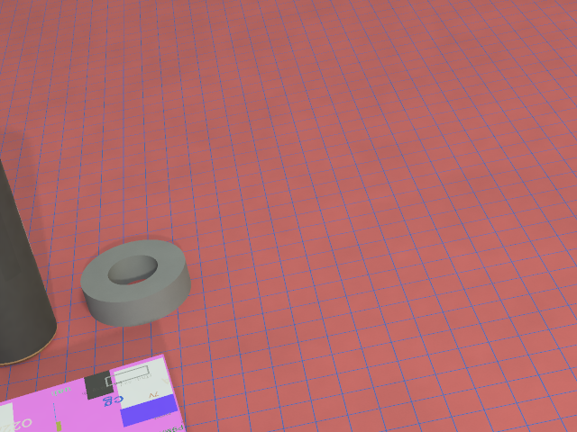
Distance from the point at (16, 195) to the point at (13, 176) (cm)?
roughly 3.2 cm
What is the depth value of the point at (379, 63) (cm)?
roughly 93.4 cm
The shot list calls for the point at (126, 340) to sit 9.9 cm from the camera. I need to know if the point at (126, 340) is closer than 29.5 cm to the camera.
no
